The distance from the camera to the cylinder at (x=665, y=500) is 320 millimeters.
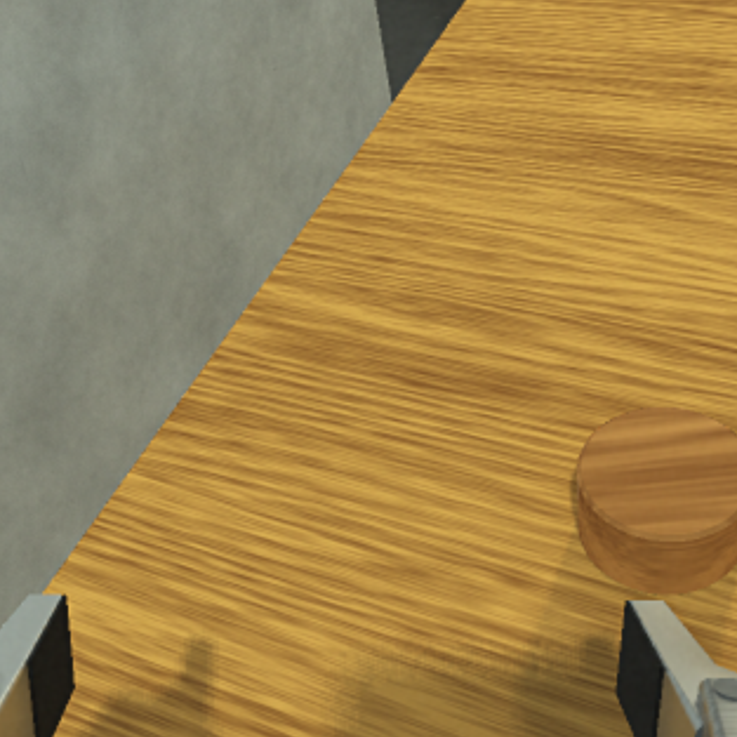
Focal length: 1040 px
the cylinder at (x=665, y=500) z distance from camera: 320 millimeters
